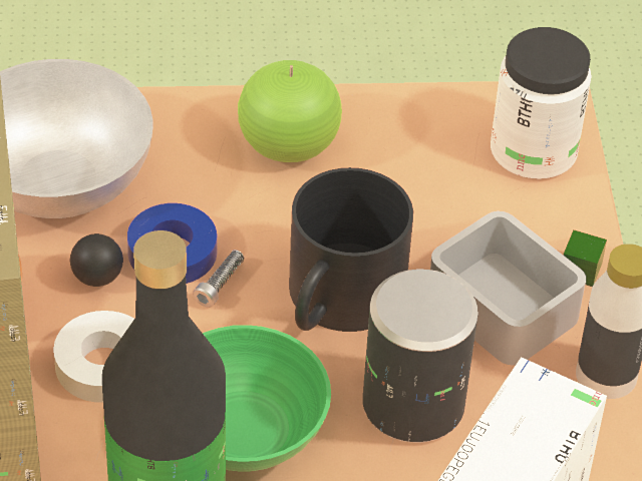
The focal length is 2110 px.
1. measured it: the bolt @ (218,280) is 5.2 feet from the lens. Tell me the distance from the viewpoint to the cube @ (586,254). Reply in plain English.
Depth: 5.2 feet.
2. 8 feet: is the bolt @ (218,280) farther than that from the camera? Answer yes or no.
no
